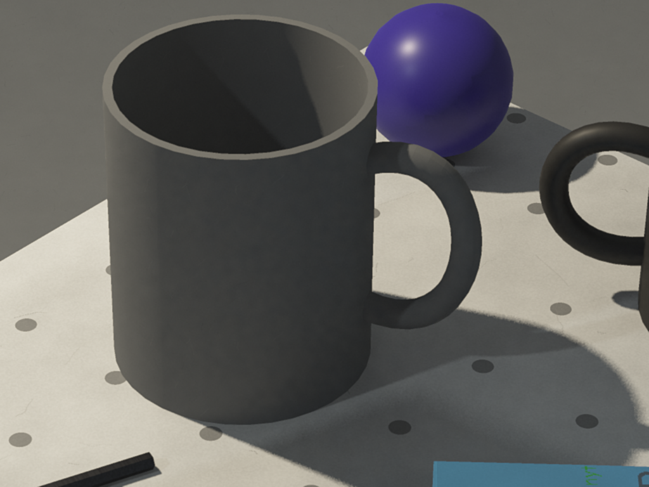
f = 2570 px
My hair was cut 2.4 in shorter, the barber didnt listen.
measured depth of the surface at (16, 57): 110 in
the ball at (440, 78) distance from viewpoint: 36 in
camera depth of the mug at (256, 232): 31 in
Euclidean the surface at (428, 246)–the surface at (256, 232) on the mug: 5 in
